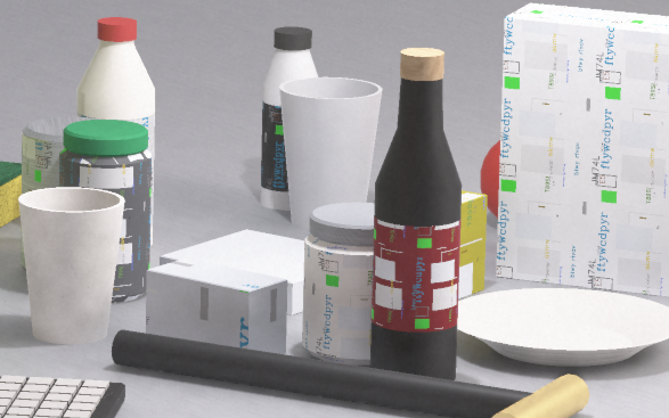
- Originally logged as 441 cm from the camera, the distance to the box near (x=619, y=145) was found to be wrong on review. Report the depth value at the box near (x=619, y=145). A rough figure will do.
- Approx. 370 cm
